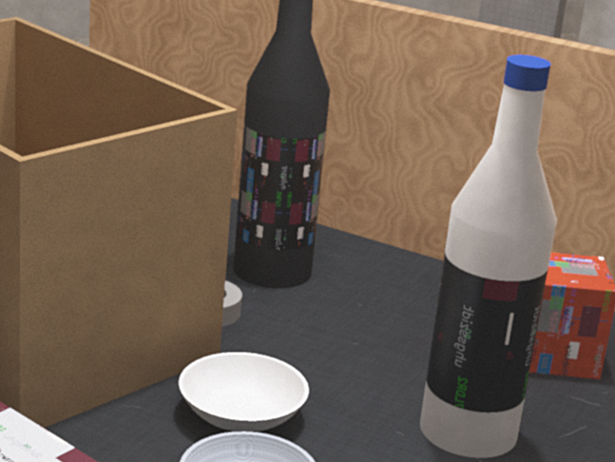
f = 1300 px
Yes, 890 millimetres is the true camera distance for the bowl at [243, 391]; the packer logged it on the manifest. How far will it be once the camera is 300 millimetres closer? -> 590 millimetres
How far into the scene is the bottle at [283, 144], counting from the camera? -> 995 millimetres
